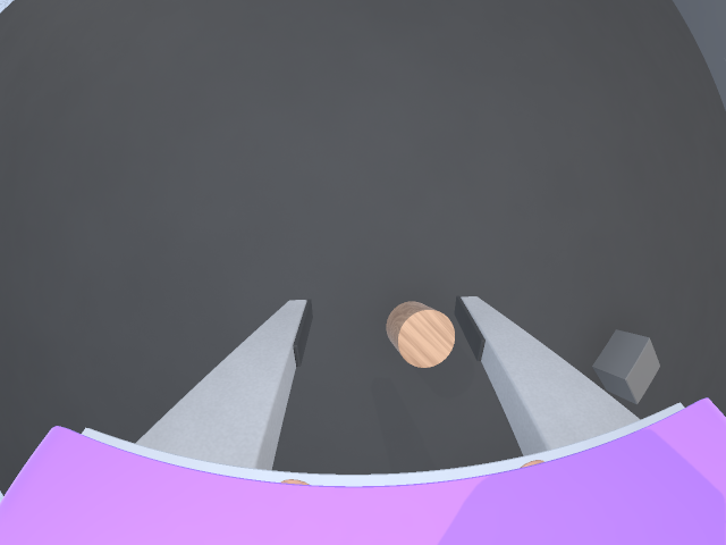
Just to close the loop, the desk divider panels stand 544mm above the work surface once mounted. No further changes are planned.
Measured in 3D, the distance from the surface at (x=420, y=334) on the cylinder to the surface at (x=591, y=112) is 205mm.
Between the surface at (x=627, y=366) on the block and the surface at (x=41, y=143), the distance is 426mm.
